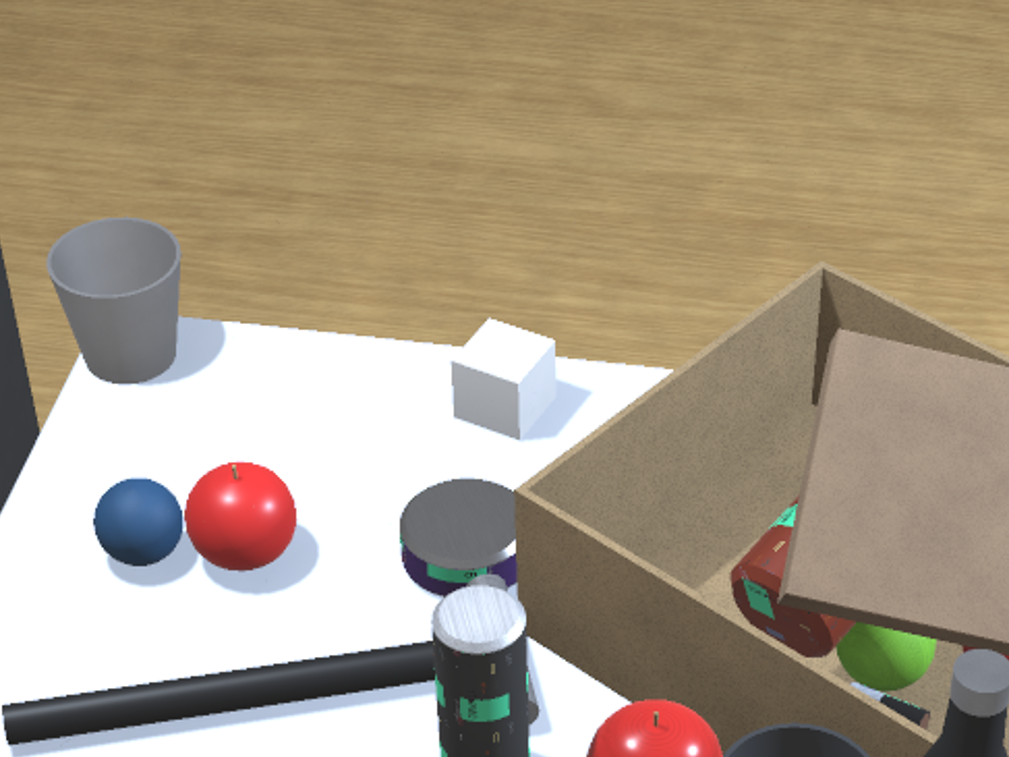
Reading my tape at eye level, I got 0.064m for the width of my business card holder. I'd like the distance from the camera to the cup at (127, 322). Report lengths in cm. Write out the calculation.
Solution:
Real size ≈ 7.8 cm
Edges: (61, 300), (177, 300)
Size in the image = 177 − 61 = 116 px
Focal length ≈ 2460 px
Depth = focal length × real size ÷ size in the image = 2460 × 7.8 ÷ 116 = 165.4 cm
